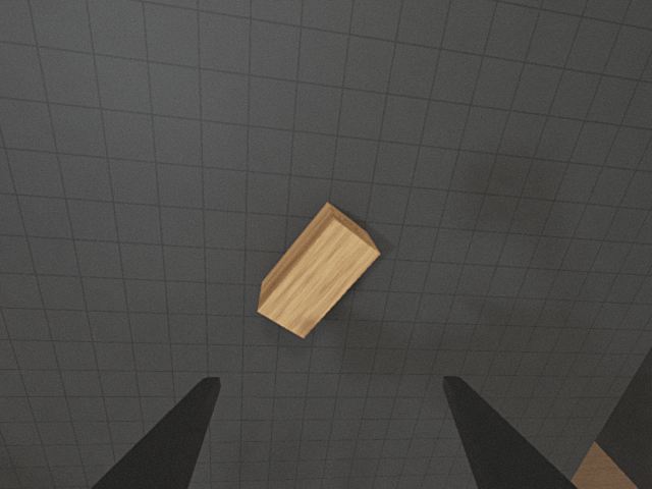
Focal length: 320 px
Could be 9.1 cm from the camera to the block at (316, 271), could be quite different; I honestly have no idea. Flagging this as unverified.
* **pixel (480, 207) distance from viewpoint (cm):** 20.6
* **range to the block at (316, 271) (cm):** 17.2
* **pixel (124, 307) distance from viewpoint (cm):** 20.7
